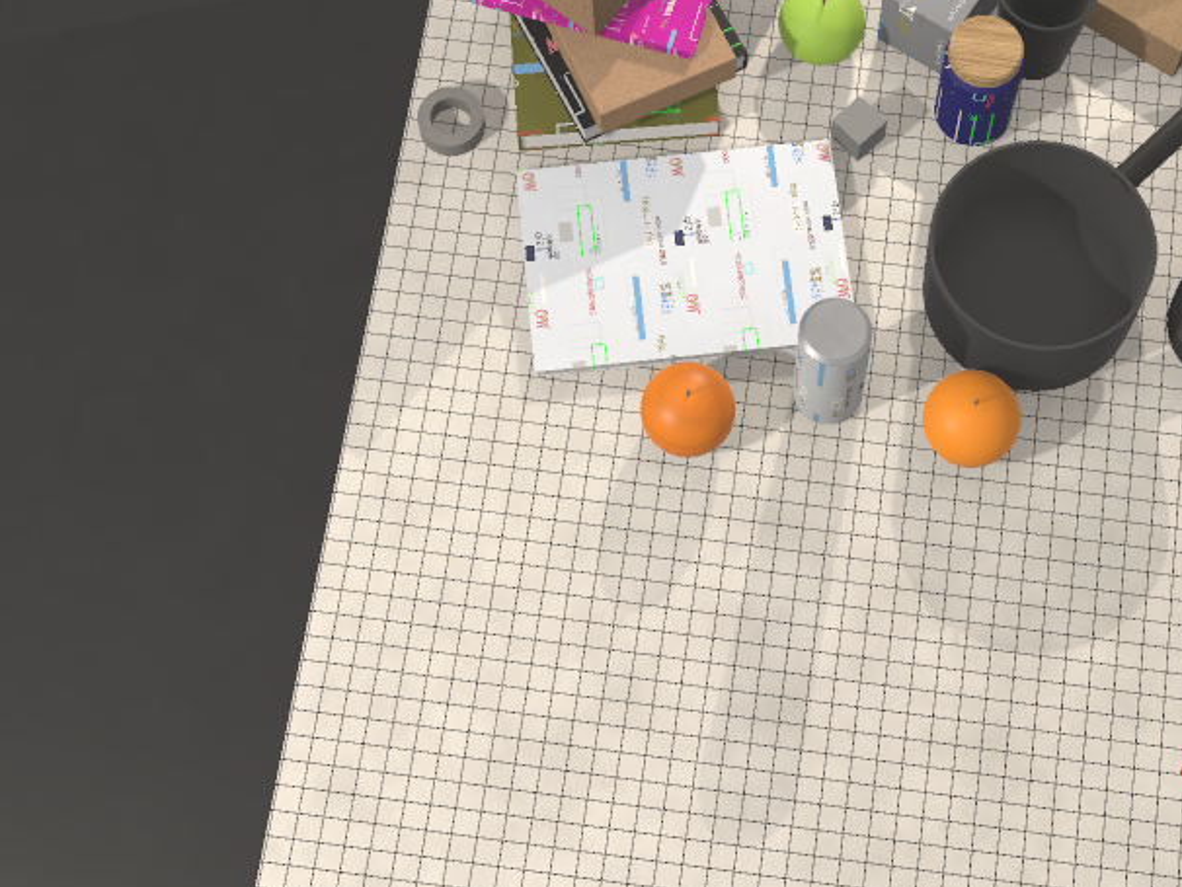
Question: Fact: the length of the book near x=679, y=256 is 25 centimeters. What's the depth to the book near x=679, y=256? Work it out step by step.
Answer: Real span = 25.0 cm (your figure)
Edge pixels: (525, 274), (843, 242)
Span in the image = √((843 - 525)² + (274 - 242)²) = 320 px
Focal length ≈ 2680 px
Distance = focal length · real span / span in the image = 2680 · 25.0 / 320 = 209.4 cm
